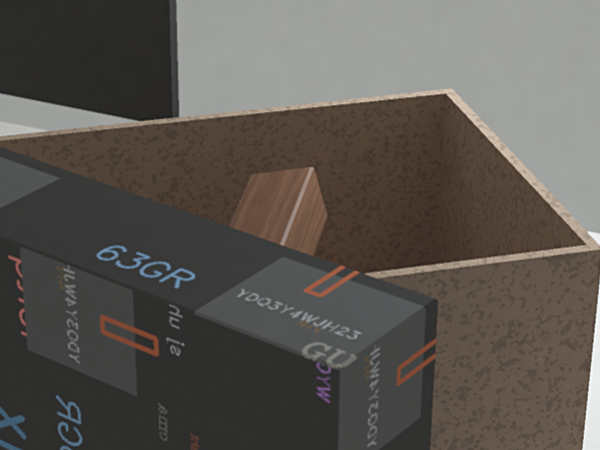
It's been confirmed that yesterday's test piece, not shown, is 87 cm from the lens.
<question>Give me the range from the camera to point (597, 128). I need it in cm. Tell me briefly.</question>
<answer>Point (597, 128) is at a depth of 349.9 centimeters.</answer>
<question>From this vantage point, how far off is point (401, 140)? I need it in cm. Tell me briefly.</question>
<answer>Point (401, 140) has a depth from the camera of 98.1 centimeters.</answer>
